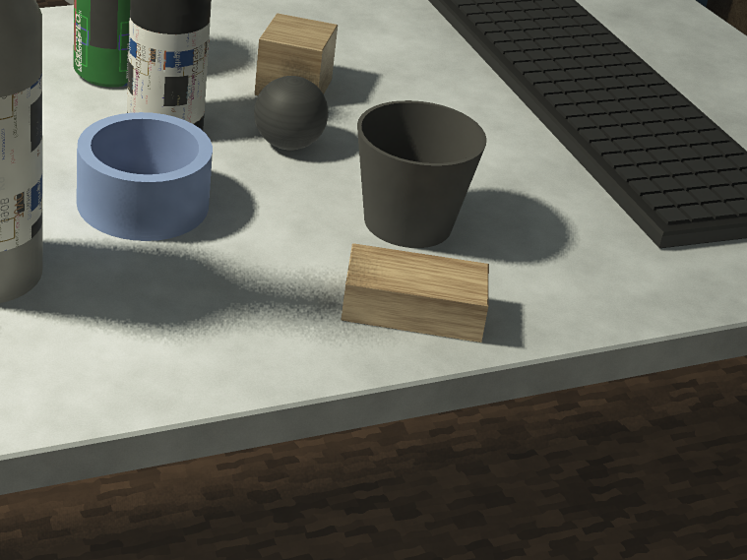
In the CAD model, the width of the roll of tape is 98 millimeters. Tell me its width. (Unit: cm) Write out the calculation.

Real size = 9.8 cm (from the question)
Answer: 9.8 cm
